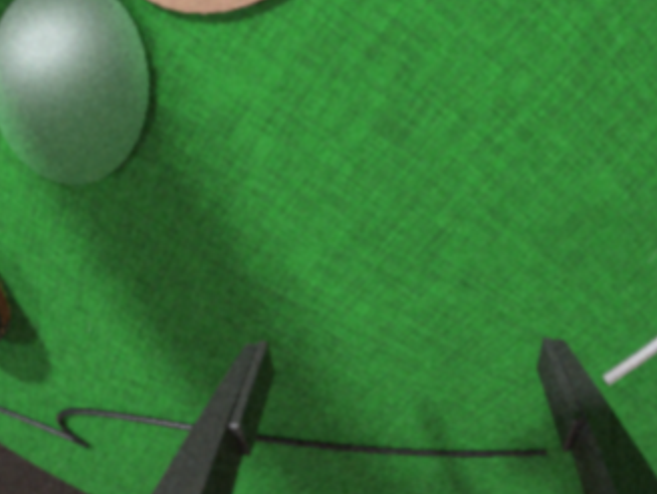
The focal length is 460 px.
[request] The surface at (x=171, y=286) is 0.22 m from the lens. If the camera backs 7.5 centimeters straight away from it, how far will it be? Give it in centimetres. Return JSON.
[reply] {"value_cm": 29.5}
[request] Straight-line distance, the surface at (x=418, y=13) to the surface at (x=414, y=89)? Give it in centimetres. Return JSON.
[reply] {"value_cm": 2.9}
